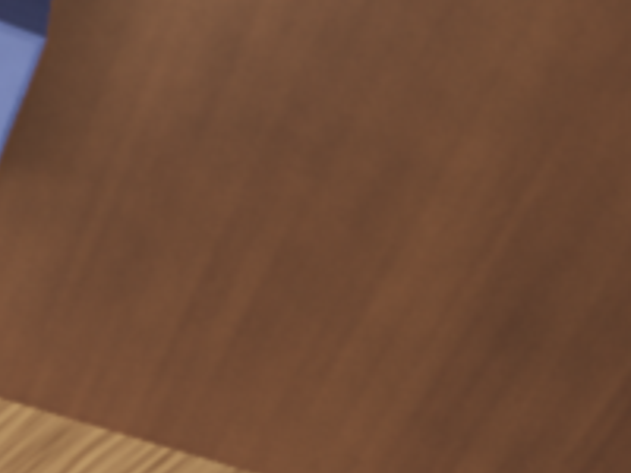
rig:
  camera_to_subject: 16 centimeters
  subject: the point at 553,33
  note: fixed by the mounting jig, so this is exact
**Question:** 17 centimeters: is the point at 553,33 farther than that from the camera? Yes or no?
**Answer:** No

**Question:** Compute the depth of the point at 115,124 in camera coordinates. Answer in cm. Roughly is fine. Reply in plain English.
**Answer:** The camera sees the point at 115,124 at a depth of 16 centimeters.

